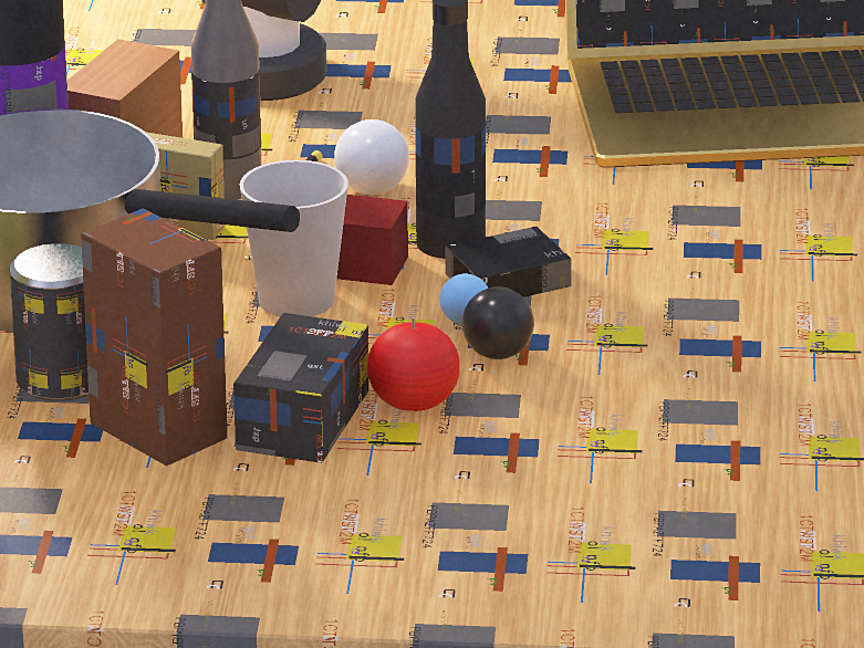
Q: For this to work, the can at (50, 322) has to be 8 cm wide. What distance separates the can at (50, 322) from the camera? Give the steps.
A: True size ≈ 5.8 cm
Opposite edges: (13, 324), (84, 321)
Apparent size = √((84 - 13)² + (324 - 321)²) = 71 px
Focal length ≈ 4160 px
Depth = focal length · true size / apparent size = 4160 · 5.8 / 71 = 339.8 cm
